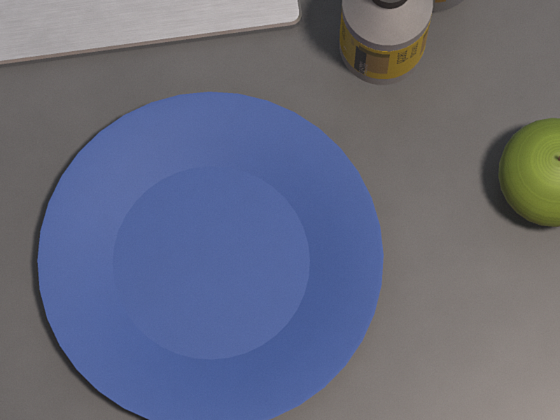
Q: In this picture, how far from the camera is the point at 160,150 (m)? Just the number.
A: 1.53
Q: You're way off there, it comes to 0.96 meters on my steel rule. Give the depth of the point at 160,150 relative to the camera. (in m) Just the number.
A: 0.96
